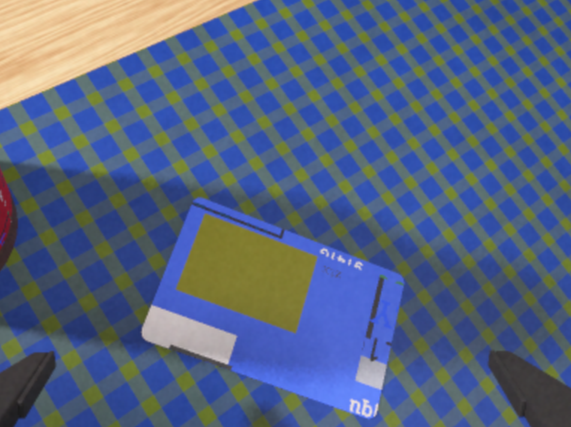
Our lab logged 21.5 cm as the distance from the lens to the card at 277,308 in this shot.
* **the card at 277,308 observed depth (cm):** 21.5
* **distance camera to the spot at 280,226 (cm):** 22.6
